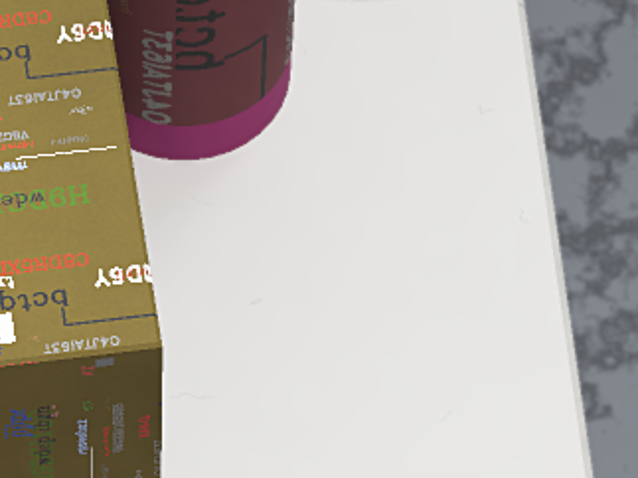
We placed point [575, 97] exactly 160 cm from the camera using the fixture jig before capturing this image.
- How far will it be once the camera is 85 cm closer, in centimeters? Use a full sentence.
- That would be 75 cm.
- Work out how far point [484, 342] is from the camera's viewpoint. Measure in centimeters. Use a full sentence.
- Point [484, 342] is at a depth of 84.2 cm.
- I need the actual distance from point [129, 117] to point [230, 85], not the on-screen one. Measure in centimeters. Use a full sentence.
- Going straight from point [129, 117] to point [230, 85] covers 2.1 cm.
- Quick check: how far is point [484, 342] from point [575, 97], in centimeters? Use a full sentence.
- As the crow flies, point [484, 342] to point [575, 97] is 76.3 cm.
